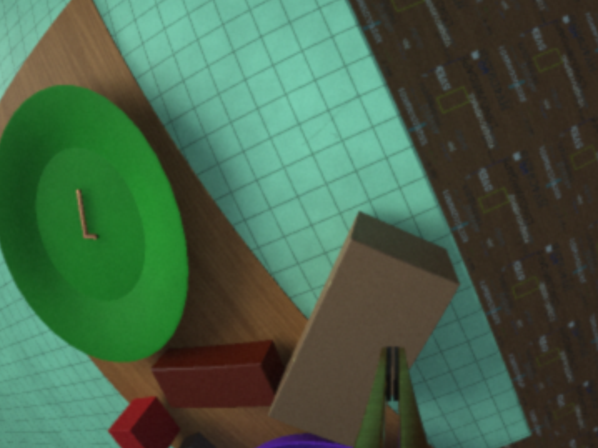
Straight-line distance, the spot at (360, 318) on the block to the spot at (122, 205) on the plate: 186 millimetres.
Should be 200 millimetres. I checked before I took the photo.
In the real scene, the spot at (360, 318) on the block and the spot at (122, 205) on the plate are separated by 200 millimetres, point to point.
